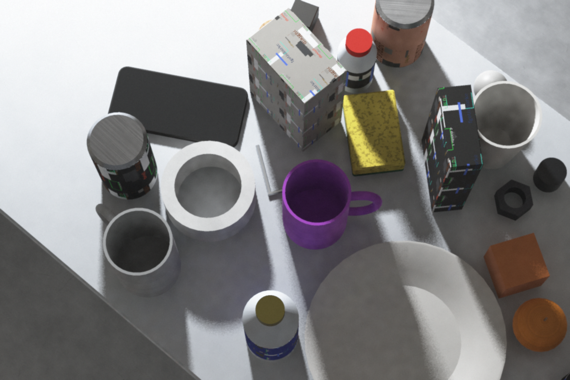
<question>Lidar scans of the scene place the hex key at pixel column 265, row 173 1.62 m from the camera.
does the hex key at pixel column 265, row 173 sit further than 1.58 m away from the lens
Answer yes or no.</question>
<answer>Yes.</answer>
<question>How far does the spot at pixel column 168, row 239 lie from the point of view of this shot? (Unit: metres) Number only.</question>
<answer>1.57</answer>
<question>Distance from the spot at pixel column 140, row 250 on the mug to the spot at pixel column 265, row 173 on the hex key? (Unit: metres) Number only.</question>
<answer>0.18</answer>
